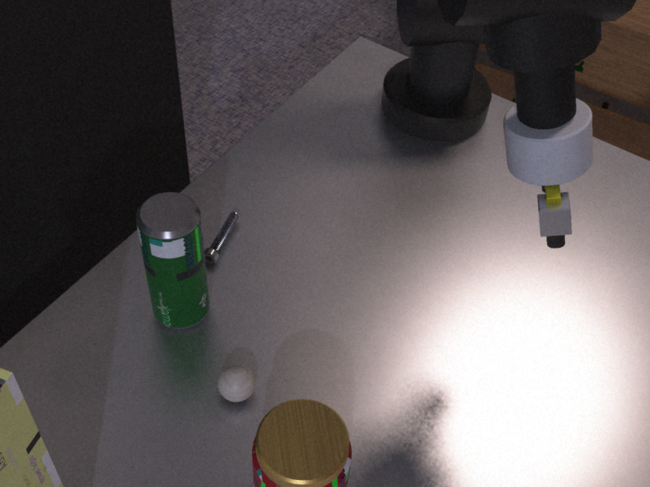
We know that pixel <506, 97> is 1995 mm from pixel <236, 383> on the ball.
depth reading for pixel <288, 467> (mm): 762
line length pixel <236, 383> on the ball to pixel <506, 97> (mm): 1995
